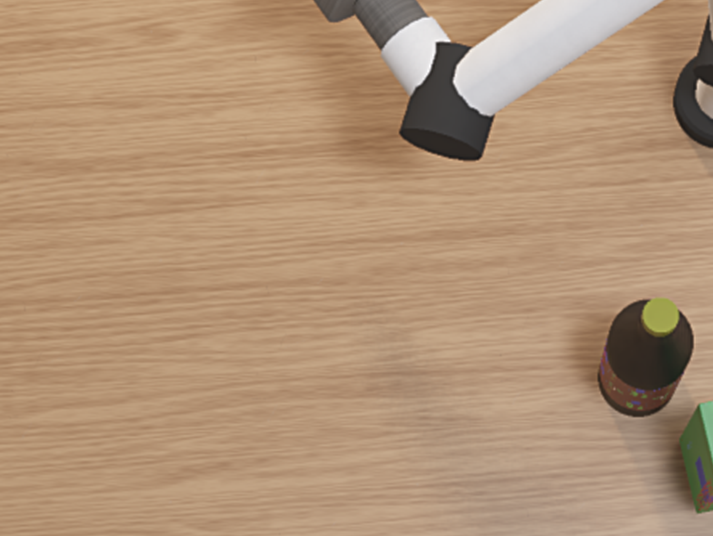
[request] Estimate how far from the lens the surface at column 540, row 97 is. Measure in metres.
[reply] 2.31 metres
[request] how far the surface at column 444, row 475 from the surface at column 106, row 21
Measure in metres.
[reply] 0.57 metres
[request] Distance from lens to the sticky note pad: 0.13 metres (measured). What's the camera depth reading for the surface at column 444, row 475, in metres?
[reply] 2.23 metres
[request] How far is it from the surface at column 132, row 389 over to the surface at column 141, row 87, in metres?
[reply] 0.3 metres
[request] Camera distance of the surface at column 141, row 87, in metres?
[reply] 2.33 metres
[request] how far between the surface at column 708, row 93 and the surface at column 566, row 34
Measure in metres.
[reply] 0.36 metres
